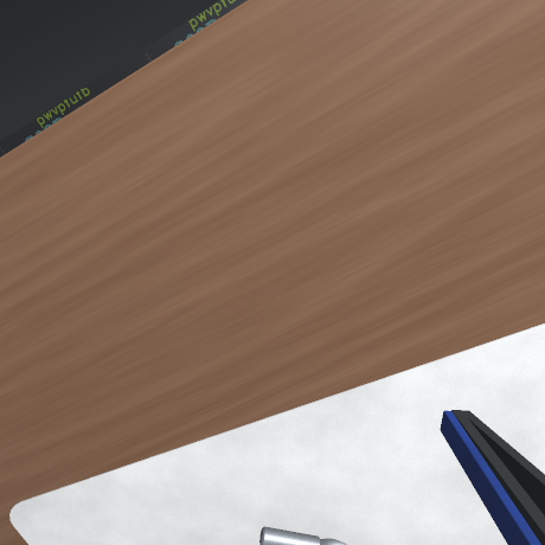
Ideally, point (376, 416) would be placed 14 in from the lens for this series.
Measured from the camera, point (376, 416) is 8.9 in away.
